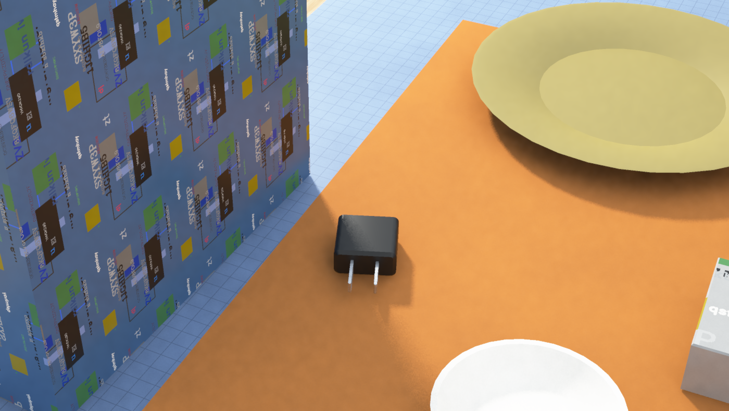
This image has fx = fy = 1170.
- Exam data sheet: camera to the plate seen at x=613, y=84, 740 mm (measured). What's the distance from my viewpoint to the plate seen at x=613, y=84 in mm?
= 740
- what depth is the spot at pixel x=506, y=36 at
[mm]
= 767
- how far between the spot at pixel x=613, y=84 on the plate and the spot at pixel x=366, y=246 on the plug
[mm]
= 238
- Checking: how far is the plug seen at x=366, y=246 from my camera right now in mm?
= 590
